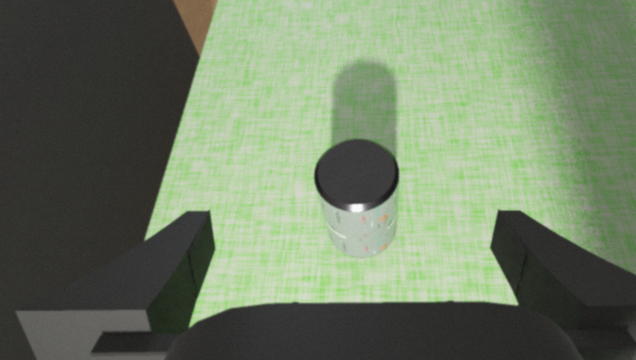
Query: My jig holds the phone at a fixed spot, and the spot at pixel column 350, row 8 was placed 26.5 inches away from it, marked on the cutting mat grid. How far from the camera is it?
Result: 26.5 inches
